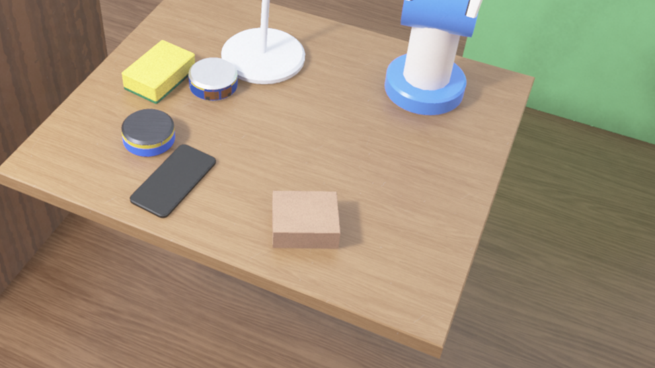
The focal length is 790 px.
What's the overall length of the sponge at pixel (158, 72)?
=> 12.1 cm
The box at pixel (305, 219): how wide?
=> 9.5 cm
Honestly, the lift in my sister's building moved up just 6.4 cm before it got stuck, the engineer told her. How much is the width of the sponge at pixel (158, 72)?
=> 8.4 cm
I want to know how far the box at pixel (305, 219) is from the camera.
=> 114.4 cm
